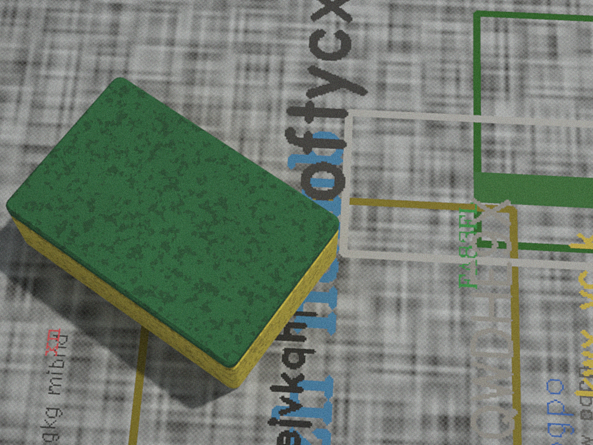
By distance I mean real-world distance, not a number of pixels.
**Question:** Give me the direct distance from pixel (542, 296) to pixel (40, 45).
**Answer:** 237mm

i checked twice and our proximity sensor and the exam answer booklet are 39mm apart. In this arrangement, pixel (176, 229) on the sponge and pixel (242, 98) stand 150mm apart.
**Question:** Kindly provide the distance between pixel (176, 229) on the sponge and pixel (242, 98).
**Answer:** 150mm

